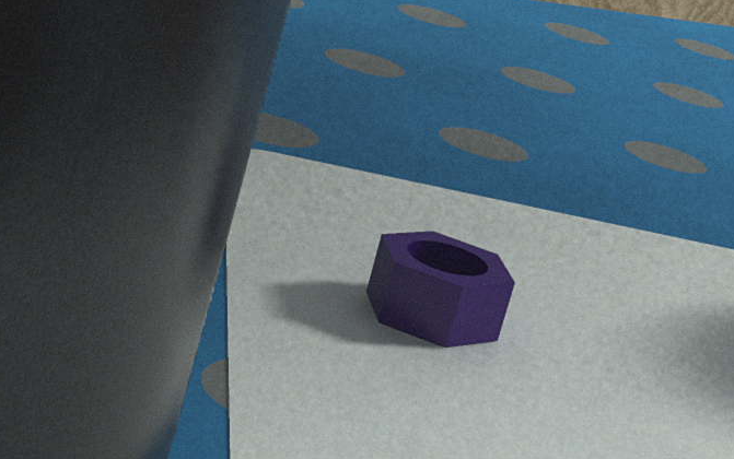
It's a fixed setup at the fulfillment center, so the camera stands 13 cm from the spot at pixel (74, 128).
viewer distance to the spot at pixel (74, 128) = 13 cm
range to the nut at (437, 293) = 24.1 cm
